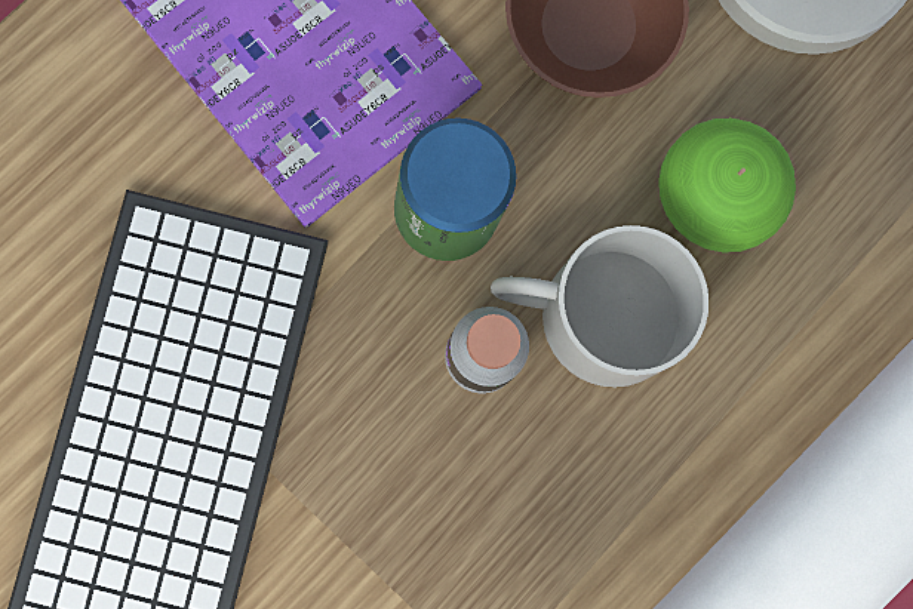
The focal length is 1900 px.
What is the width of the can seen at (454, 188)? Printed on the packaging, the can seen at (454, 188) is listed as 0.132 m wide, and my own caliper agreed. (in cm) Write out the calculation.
Physical size ≈ 13.2 cm (as stated)
No estimate is needed, so the answer is 13.2 cm.
